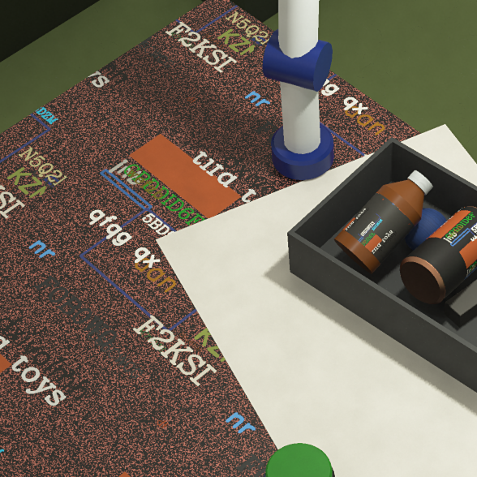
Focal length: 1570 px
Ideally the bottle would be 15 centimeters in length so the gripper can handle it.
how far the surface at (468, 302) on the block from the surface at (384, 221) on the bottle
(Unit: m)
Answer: 0.14 m.
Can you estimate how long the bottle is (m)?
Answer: 0.13 m.
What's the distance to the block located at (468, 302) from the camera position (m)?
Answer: 1.85 m.
